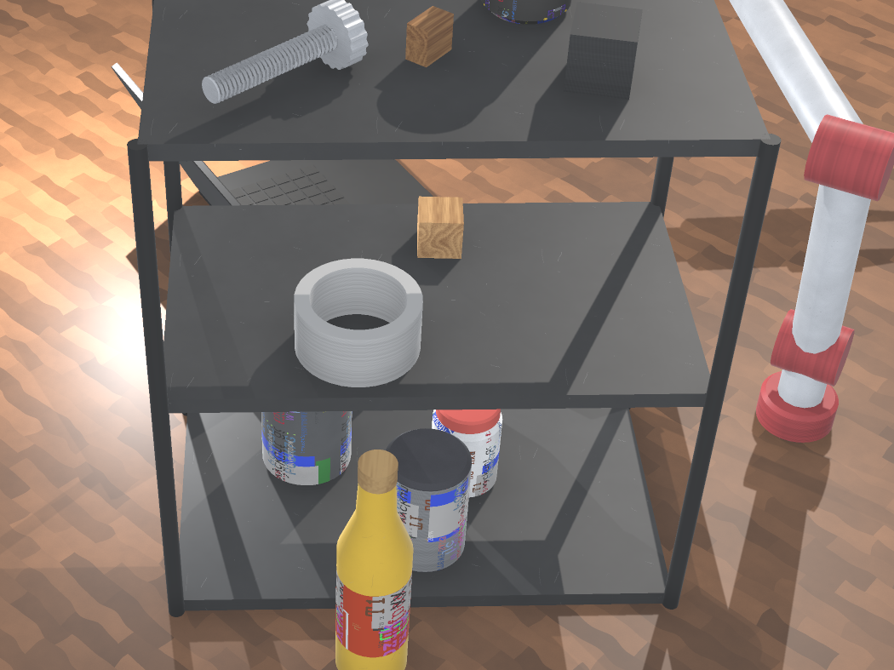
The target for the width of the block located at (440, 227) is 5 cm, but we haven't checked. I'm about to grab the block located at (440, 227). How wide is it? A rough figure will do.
4 cm.
